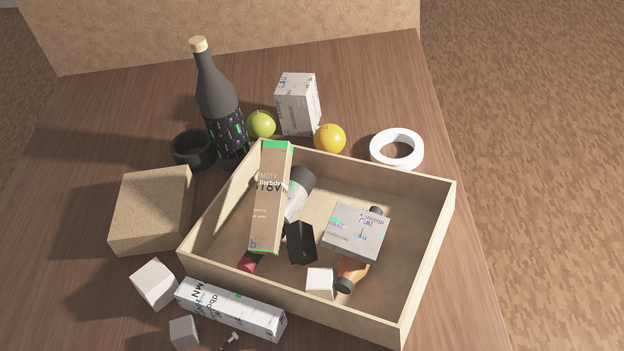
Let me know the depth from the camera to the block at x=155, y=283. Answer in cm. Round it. Its depth is about 90 cm.
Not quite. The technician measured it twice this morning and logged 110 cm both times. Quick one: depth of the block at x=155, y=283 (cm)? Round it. I'll go with the given 110 cm.
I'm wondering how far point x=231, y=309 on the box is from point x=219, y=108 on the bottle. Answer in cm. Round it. I get 46 cm.
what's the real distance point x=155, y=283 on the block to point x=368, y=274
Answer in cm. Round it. 44 cm
